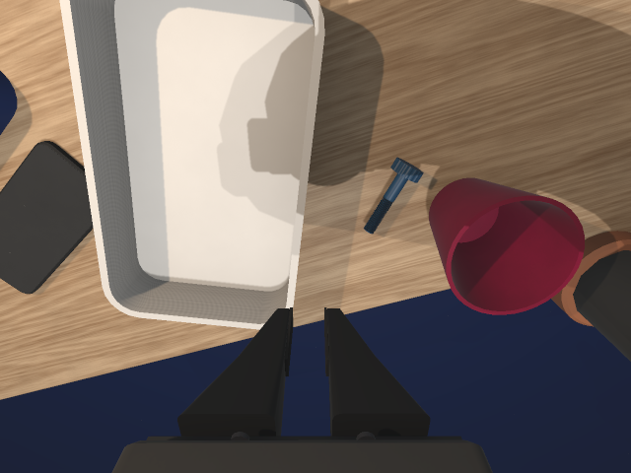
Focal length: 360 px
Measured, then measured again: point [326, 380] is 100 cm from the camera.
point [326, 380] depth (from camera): 100 cm
